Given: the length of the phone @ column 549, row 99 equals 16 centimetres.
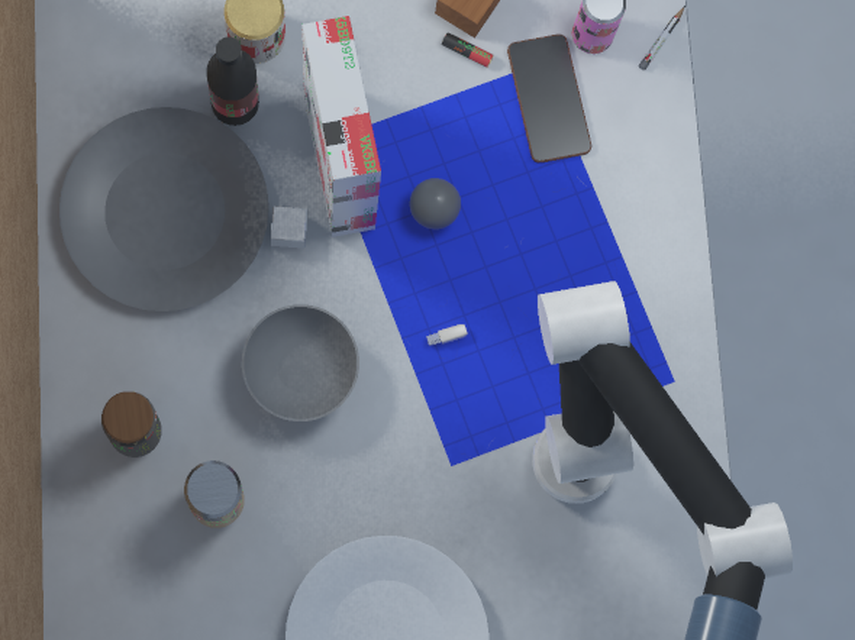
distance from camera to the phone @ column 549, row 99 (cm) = 301
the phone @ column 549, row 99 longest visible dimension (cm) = 16
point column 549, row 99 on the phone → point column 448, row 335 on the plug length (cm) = 33
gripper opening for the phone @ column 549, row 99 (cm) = 8
